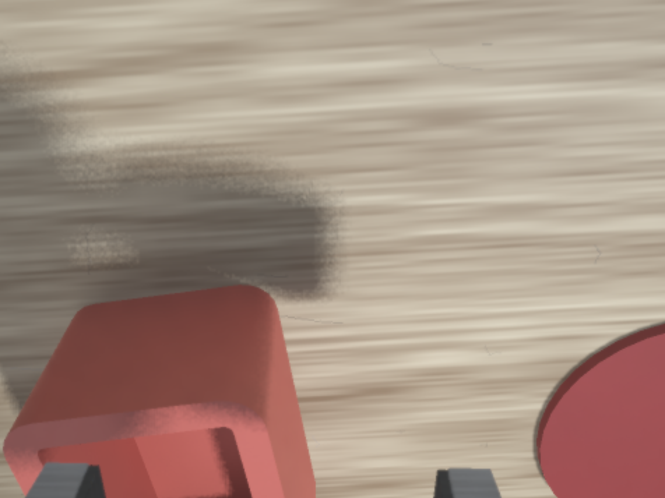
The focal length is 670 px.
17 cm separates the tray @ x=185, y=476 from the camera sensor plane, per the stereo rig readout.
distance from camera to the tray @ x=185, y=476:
17 cm
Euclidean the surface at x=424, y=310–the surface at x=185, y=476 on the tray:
7.6 cm
